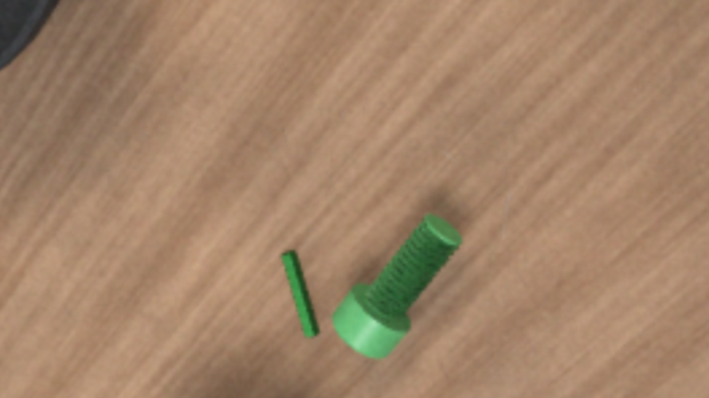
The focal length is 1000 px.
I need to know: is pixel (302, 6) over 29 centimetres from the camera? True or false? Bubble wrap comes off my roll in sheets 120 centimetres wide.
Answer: True
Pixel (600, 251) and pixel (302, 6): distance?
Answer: 13 centimetres
